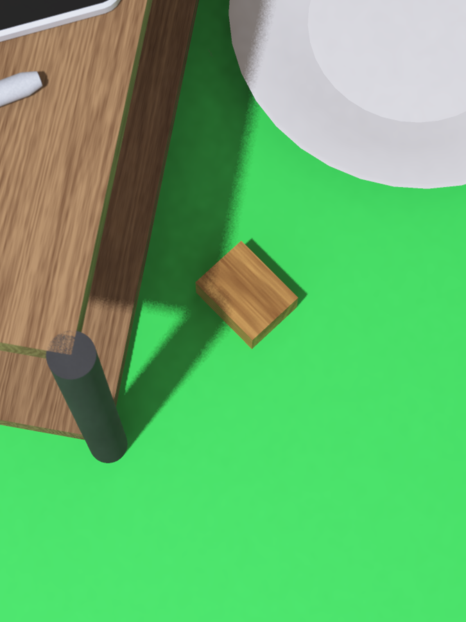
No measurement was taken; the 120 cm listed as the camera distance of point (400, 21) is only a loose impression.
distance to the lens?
92.4 cm.
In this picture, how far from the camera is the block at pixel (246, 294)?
Maybe 86.1 cm.
